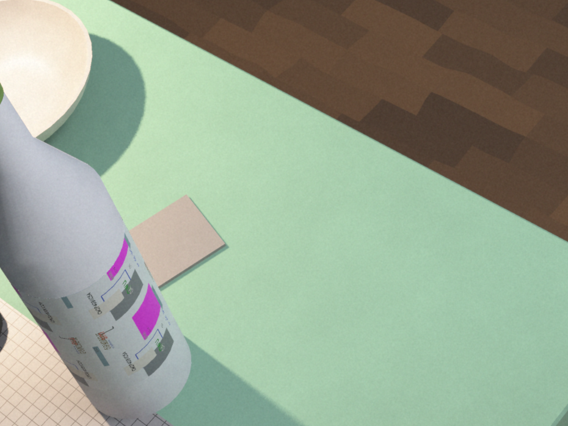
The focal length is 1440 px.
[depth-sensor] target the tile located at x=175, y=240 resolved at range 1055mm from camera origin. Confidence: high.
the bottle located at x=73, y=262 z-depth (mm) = 833
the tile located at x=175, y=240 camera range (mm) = 1055
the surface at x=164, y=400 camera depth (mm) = 973
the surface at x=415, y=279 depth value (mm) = 994
